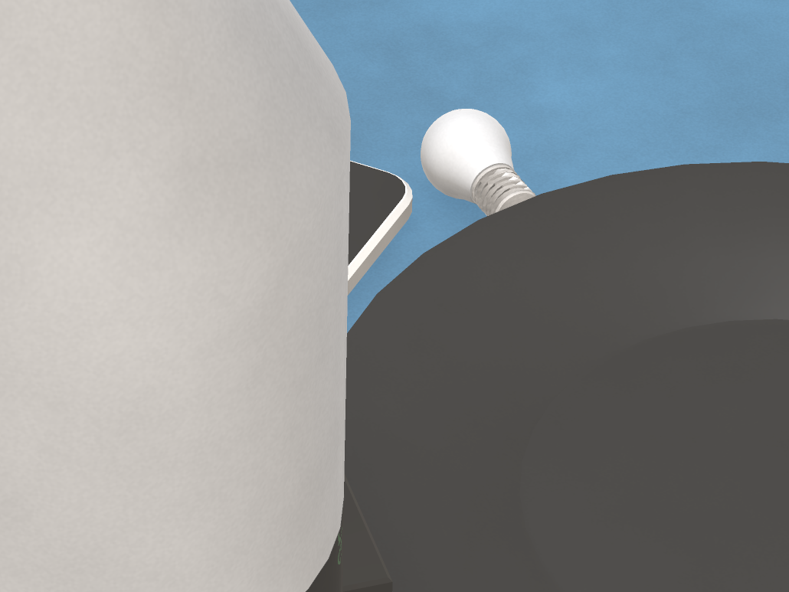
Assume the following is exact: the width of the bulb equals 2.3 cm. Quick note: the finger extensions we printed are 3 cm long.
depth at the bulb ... 76.1 cm
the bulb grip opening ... 2.3 cm
